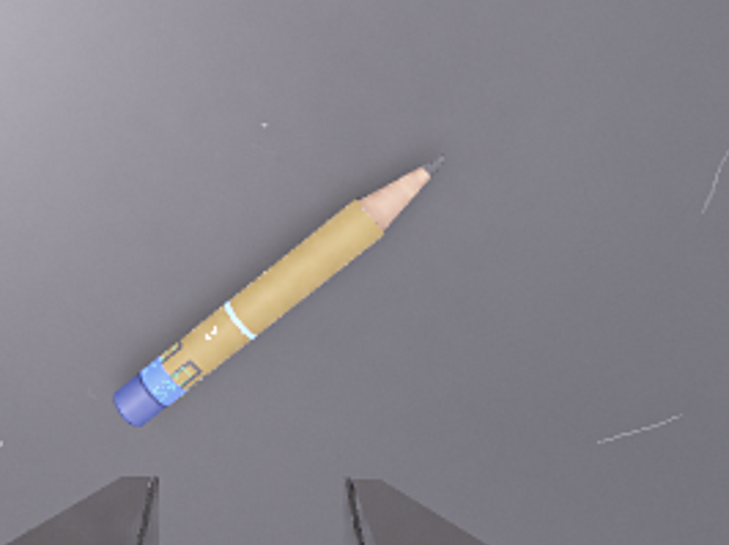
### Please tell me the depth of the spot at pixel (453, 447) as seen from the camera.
27.2 centimetres

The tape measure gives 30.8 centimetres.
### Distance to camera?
30.8 centimetres

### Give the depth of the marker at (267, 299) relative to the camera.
27.6 centimetres

